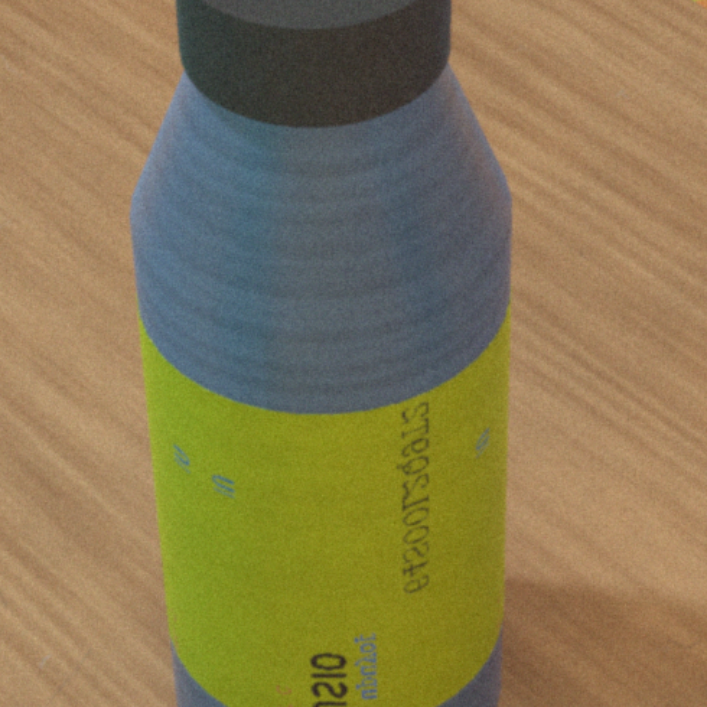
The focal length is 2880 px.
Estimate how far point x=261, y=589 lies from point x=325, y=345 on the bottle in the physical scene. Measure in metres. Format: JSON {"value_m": 0.042}
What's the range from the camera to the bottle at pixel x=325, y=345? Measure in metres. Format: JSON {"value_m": 0.319}
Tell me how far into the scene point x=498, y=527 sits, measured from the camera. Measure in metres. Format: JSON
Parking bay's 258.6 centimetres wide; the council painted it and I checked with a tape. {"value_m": 0.36}
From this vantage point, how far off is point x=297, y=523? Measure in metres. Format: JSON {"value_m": 0.338}
